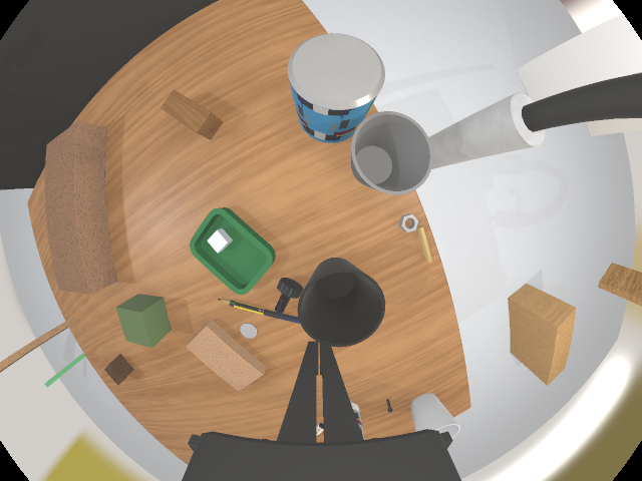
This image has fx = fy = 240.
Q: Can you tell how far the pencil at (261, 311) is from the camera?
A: About 10.9 in.
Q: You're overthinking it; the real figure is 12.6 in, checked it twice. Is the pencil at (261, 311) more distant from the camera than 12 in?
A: yes
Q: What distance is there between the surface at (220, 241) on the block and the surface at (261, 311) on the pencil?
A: I get 4.5 in.
